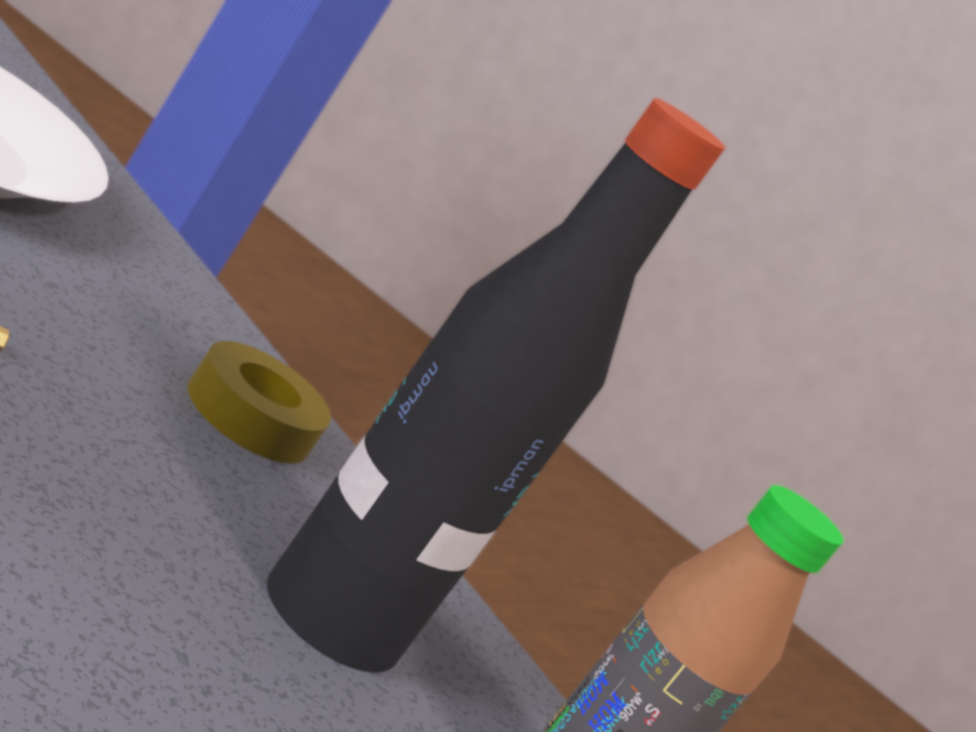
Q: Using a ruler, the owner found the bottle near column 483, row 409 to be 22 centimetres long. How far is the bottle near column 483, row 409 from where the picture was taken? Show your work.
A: True size ≈ 22.0 cm (given)
Opposite edges: (309, 643), (695, 121)
Apparent size = √((695 - 309)² + (643 - 121)²) = 649 px
Focal length ≈ 1740 px
Distance from the camera = focal length × true size / apparent size = 1740 × 22.0 / 649 = 59.0 cm
